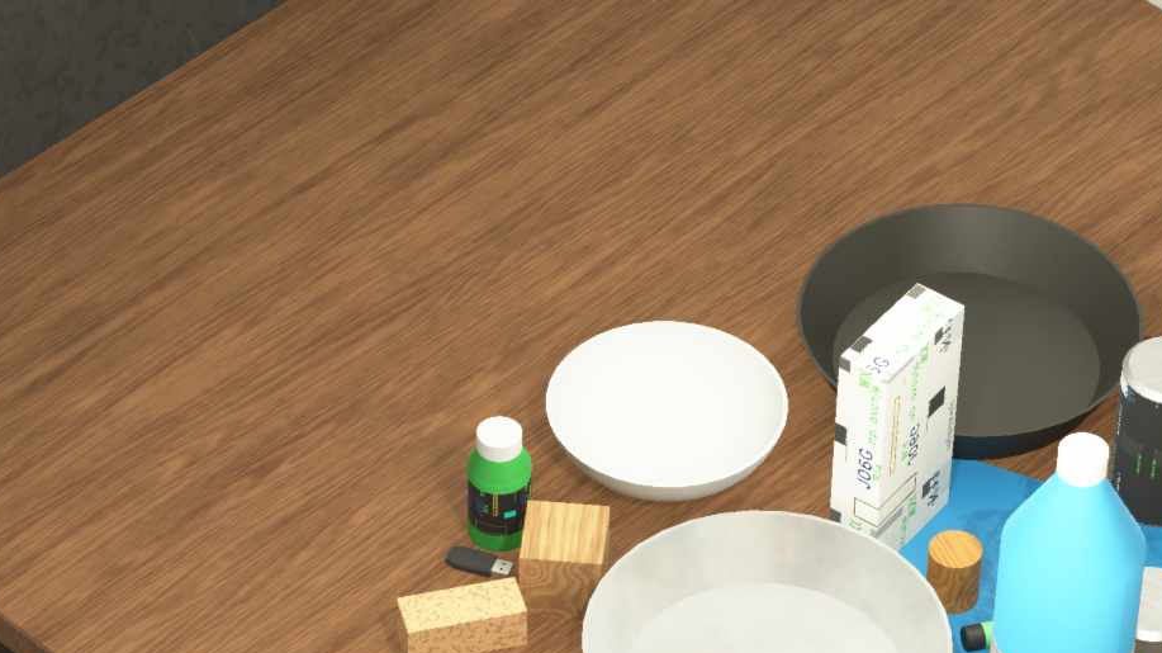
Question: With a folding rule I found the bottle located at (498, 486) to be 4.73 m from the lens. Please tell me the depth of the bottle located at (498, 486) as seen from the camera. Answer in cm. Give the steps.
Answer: Depth ≈ 473.0 cm, as given
There's nothing to calculate: the depth is 473.0 cm.
